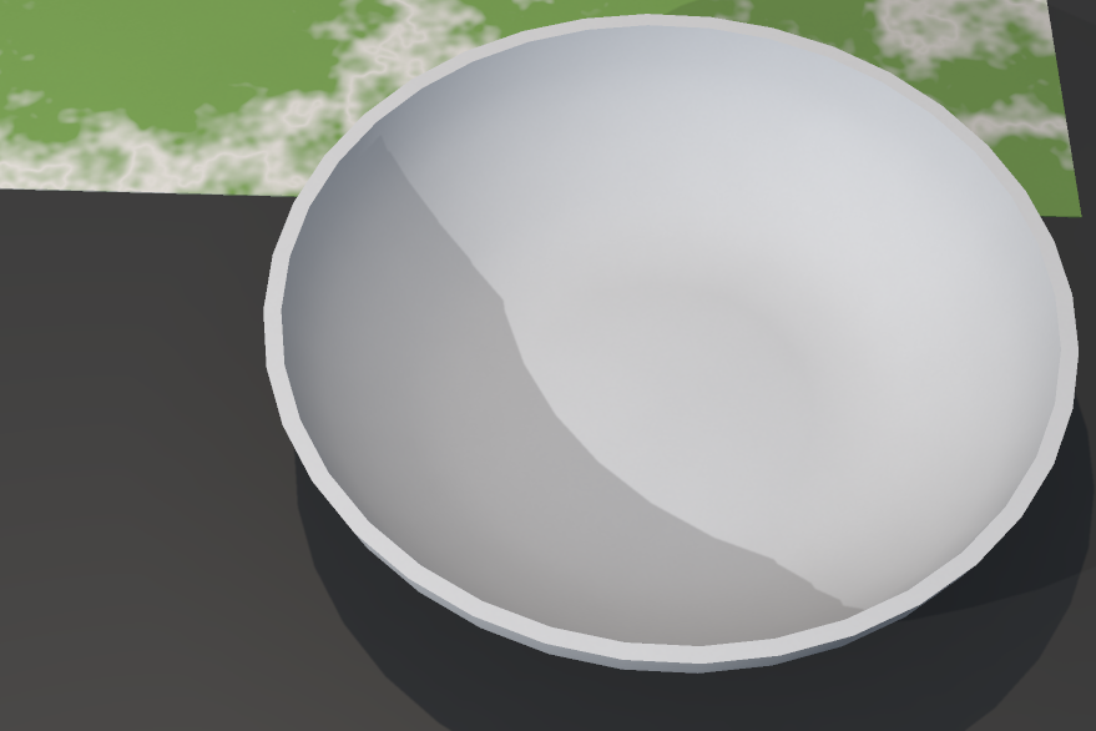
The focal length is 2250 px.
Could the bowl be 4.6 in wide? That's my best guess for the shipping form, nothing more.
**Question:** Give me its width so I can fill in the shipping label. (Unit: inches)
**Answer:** ~5.4 in

